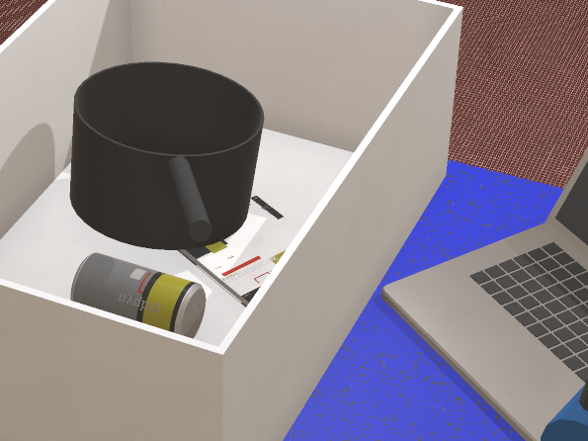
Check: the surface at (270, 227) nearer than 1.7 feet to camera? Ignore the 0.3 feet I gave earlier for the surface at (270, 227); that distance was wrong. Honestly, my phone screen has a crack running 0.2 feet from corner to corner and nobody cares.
No.
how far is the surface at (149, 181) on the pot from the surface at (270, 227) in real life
0.6 feet.
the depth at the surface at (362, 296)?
5.8 feet.
